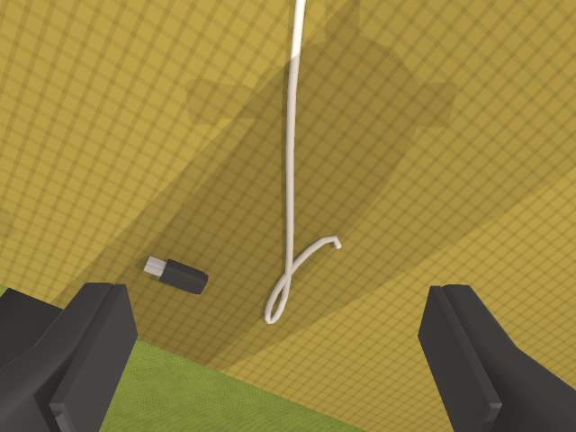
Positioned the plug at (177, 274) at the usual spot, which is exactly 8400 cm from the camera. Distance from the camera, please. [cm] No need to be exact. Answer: It looks closer to 33 cm, so I'd double-check that 8400 cm.
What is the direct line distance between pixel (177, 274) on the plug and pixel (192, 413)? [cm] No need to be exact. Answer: roughly 188 cm
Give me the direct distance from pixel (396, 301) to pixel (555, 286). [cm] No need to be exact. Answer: I'd say 15 cm.
